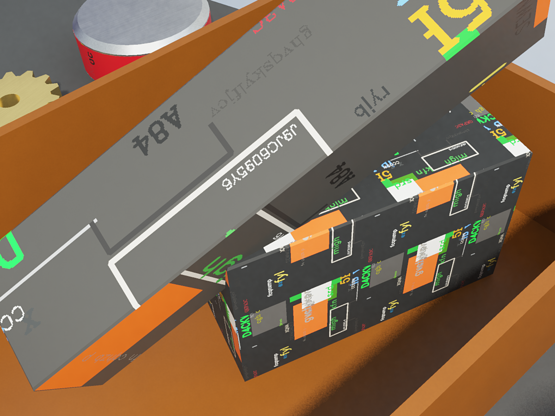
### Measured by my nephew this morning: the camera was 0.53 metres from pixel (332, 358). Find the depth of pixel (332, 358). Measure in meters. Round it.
0.53

